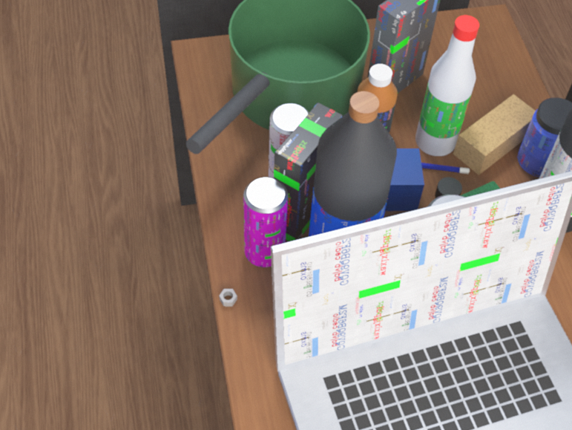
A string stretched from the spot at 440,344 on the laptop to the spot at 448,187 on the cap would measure 0.23 m.
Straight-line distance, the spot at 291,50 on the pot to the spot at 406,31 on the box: 0.22 m.
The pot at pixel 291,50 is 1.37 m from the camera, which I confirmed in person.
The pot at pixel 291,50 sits 1.37 m from the camera.
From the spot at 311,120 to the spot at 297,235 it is 0.17 m.
